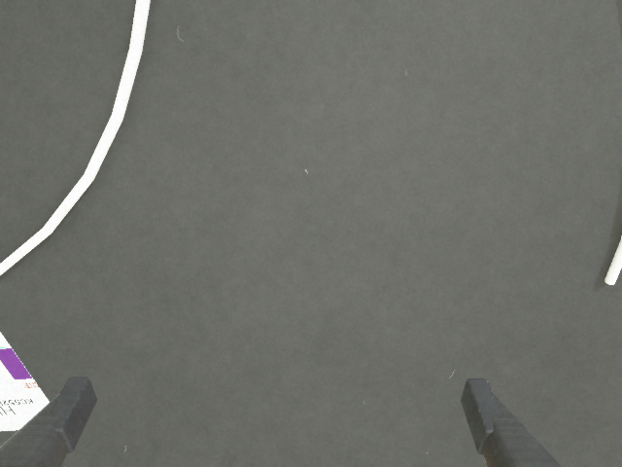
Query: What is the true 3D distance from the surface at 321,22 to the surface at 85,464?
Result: 33 centimeters
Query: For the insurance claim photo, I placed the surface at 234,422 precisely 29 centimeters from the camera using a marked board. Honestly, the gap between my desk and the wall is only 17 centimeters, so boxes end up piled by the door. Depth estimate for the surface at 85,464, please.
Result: 32 centimeters
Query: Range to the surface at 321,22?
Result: 16 centimeters
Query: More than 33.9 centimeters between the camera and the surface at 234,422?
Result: no
